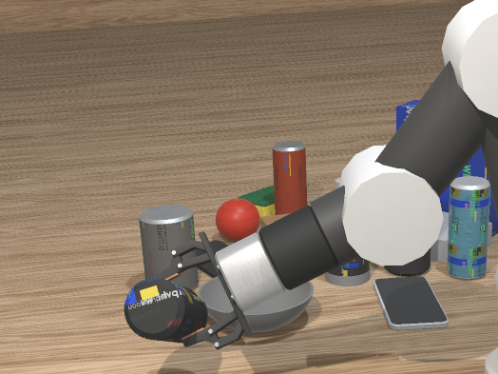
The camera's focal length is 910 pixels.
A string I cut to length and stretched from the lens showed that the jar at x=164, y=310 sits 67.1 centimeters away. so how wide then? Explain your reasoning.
Distance from the camera ≈ 67.1 cm (your figure)
Edges: (162, 341), (170, 281)
Span in pixels = √((170 − 162)² + (341 − 281)²) = 61 px
Real span = distance from the camera × span in pixels / focal length = 67.1 × 61 / 910 = 4.5 cm
